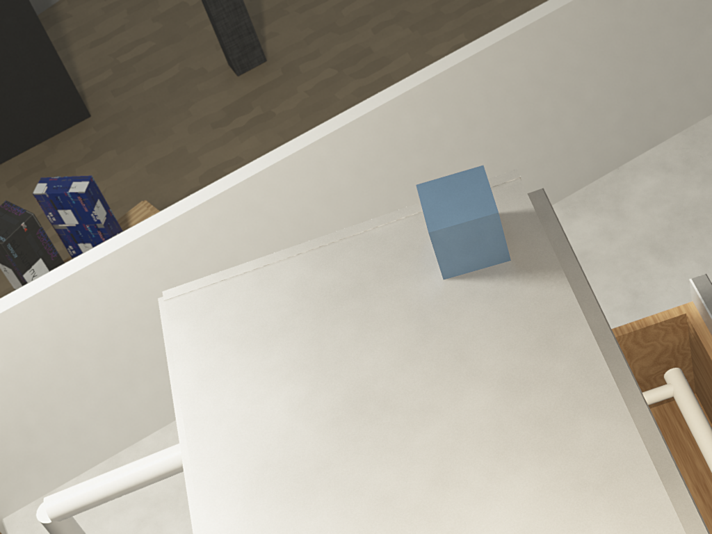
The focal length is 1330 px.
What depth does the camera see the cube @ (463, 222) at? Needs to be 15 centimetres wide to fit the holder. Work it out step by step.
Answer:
Actual size ≈ 4.0 cm
Endpoints: (428, 232), (497, 212)
Apparent size = √((497 − 428)² + (232 − 212)²) = 72 px
Distance from the camera = focal length × actual size ÷ apparent size = 1330 × 4.0 ÷ 72 = 73.9 cm
